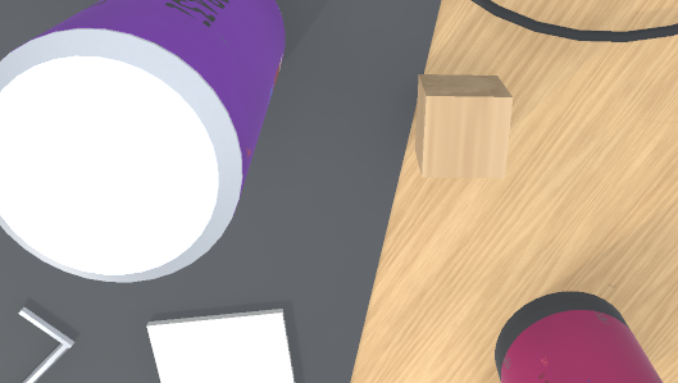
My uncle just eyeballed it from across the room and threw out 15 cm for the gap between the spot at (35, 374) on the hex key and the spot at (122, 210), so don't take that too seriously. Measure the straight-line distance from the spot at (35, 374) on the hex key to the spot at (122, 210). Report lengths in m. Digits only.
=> 0.204
